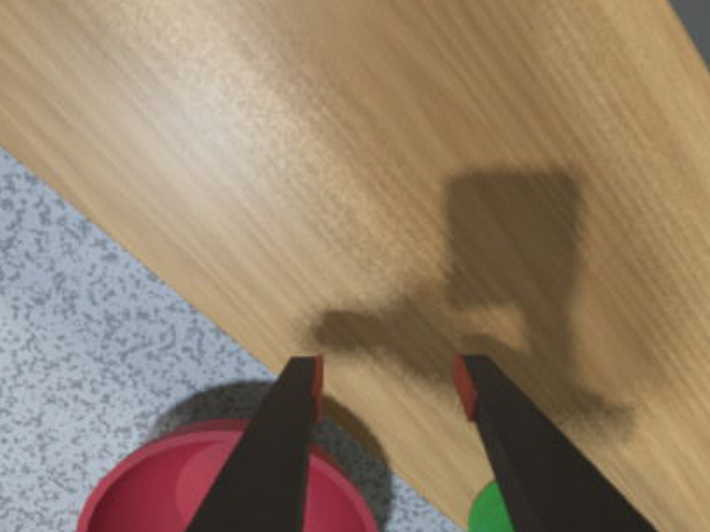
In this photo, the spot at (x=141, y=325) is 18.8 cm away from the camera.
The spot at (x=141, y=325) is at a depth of 18.8 cm.
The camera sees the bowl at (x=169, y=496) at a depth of 20.2 cm.
